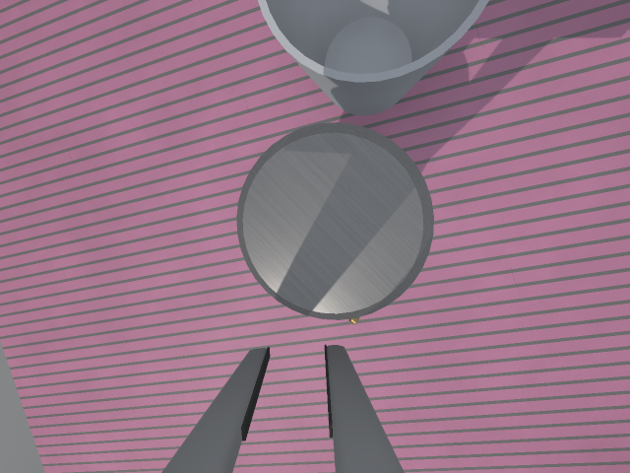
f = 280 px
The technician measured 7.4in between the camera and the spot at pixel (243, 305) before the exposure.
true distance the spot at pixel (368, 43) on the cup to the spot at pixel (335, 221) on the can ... 5.1in
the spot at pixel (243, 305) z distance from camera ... 7.4in
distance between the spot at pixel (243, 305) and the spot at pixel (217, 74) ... 5.7in
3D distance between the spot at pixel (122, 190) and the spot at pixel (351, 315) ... 7.4in
